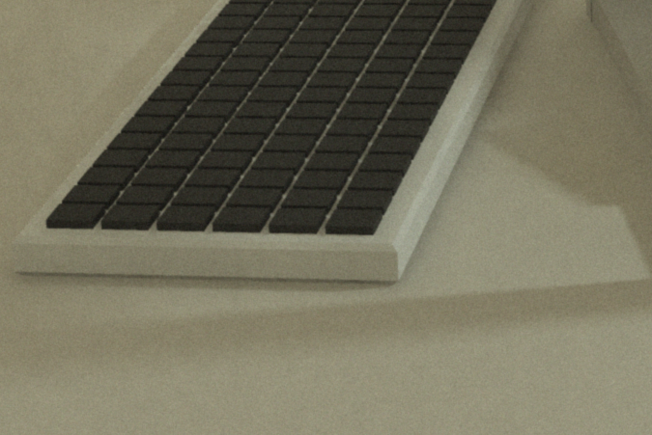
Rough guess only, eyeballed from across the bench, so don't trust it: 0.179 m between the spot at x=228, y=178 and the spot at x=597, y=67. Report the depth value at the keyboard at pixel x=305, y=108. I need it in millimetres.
1078 millimeters.
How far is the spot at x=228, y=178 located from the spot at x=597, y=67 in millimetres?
Around 217 millimeters, point to point.
